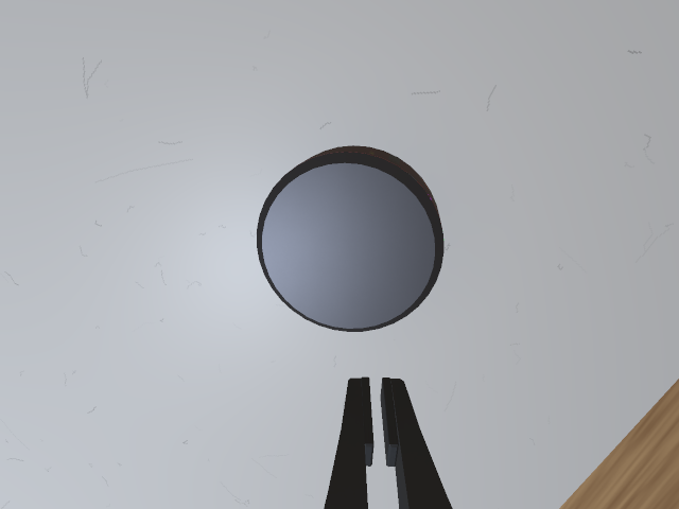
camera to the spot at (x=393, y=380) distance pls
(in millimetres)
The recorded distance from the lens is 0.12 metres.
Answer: 120 mm
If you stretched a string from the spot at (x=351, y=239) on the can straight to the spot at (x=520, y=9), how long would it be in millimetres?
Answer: ~114 mm
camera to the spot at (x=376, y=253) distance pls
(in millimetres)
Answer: ~185 mm
